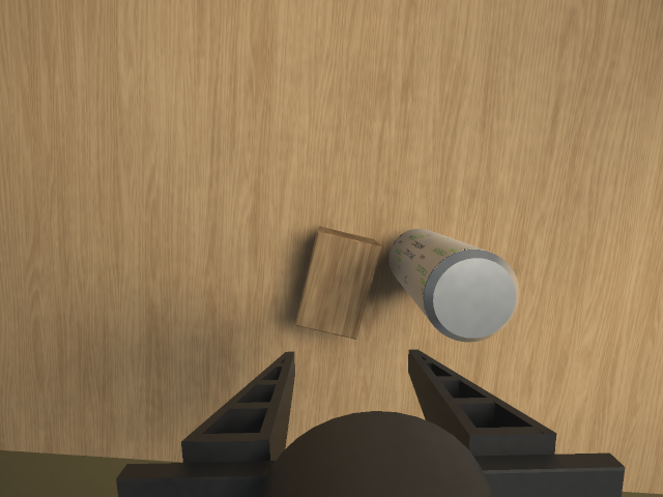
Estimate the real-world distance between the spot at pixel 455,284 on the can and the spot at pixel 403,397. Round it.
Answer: ~20 centimetres
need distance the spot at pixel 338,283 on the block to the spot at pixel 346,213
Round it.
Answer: ~7 centimetres
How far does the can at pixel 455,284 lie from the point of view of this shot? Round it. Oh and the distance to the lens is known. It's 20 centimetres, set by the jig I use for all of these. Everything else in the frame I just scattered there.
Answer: 20 centimetres
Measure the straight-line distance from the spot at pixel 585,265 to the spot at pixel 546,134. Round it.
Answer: ~13 centimetres
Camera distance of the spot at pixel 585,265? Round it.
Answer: ~34 centimetres
